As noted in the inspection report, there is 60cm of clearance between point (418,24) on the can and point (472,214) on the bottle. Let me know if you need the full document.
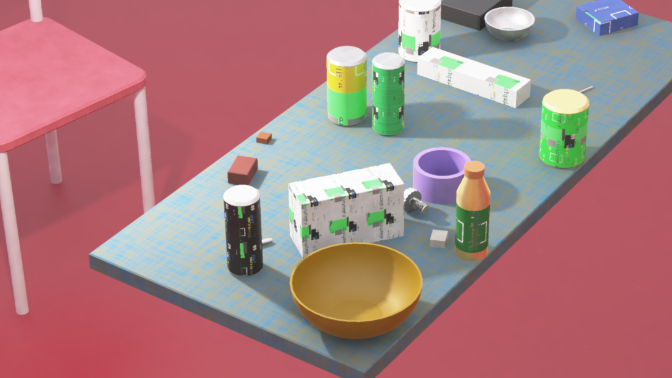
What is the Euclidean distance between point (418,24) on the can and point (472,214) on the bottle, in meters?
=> 0.6 meters
